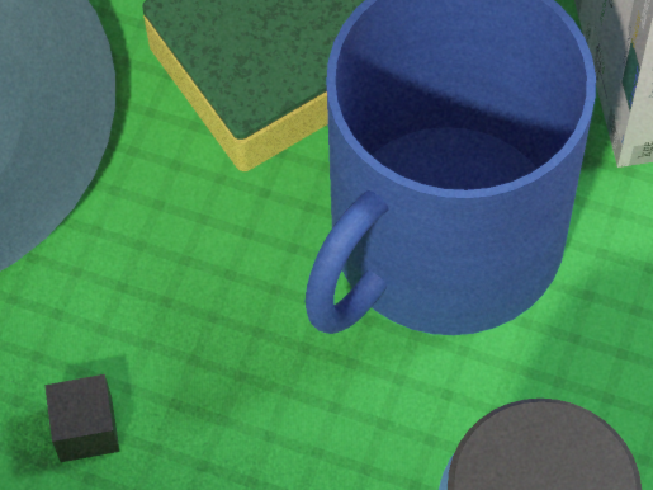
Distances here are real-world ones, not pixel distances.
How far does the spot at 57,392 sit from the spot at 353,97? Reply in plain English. Roughly 0.153 meters.
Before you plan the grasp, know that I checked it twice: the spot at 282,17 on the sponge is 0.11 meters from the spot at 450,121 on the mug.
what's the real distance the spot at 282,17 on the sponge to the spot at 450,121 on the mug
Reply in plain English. Straight line: 0.11 meters.
